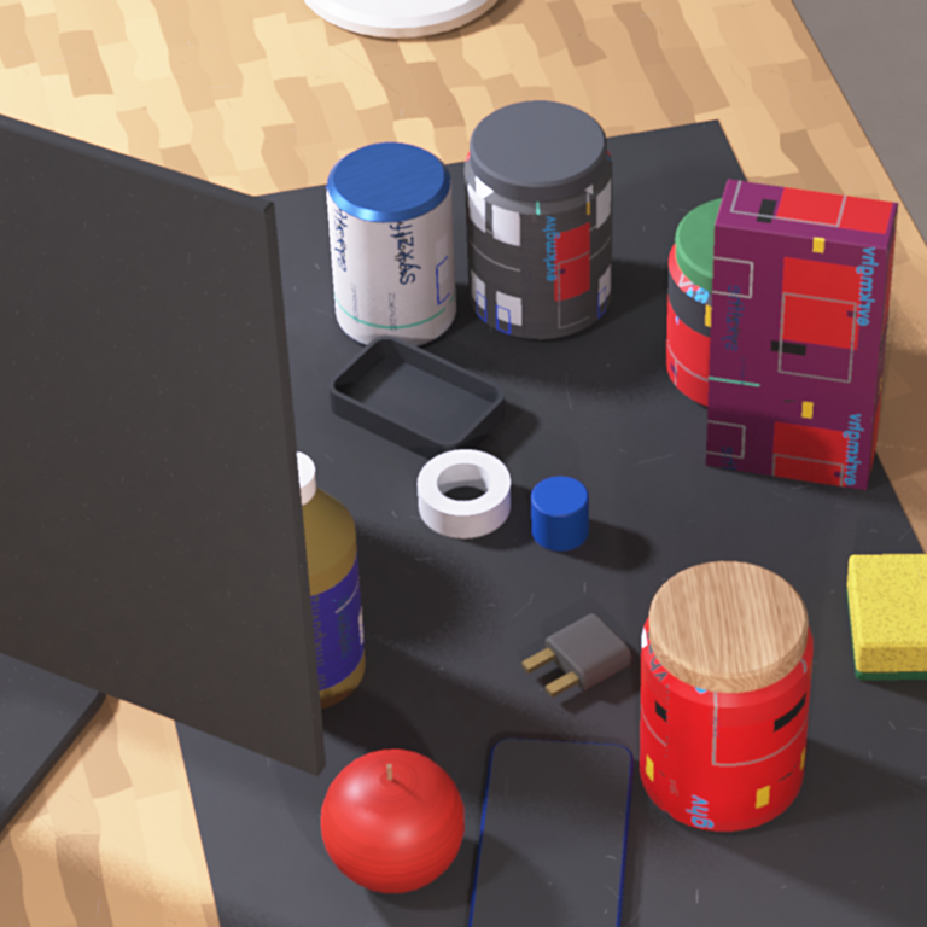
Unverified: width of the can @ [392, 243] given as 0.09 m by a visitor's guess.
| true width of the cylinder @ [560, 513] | 0.03 m |
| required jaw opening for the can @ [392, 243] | 0.07 m |
